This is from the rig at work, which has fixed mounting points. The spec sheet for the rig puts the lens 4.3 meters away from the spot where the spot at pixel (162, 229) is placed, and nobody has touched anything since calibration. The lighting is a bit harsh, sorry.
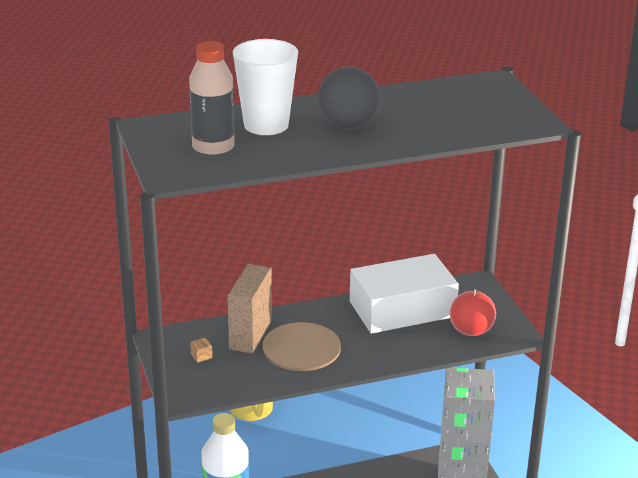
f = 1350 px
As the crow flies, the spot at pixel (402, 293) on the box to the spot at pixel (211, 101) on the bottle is 0.41 meters.
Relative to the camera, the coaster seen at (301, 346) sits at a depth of 1.73 meters.
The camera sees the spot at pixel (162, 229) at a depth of 4.3 meters.
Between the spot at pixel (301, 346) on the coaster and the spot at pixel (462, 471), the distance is 0.34 meters.
